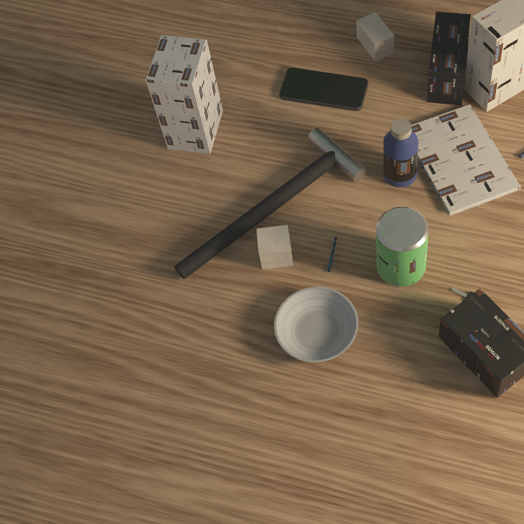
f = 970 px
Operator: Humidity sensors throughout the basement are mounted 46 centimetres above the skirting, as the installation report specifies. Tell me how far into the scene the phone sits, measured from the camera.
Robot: around 161 centimetres
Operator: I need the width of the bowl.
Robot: around 12 centimetres
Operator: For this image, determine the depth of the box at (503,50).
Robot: around 148 centimetres
